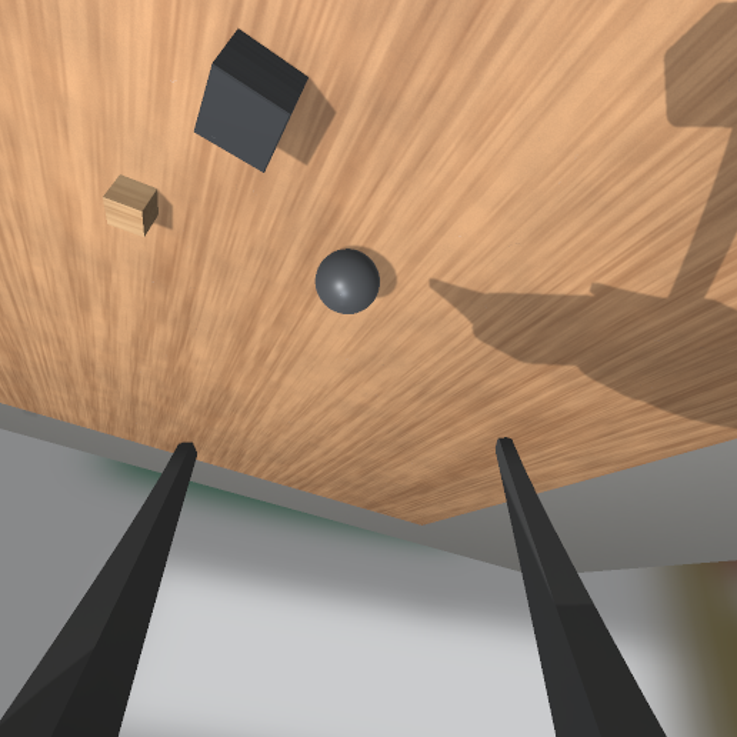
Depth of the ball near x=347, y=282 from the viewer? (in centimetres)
27.4 cm

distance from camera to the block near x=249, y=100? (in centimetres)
18.9 cm

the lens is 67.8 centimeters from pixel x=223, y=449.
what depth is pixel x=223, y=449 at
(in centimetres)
67.8 cm

